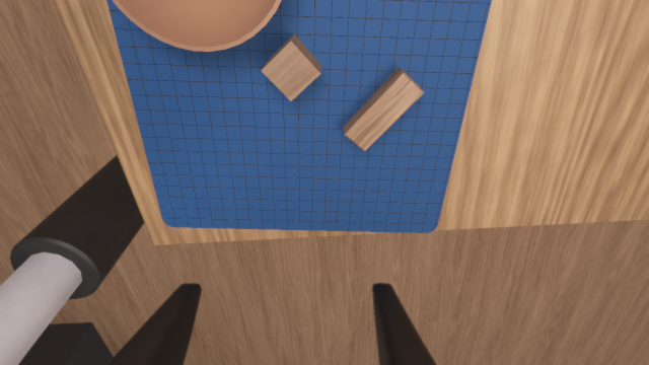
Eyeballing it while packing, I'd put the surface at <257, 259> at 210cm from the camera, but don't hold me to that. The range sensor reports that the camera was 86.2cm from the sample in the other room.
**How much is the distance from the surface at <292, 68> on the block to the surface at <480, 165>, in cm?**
20cm.

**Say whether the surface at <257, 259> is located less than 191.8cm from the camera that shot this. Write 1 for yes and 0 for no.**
1

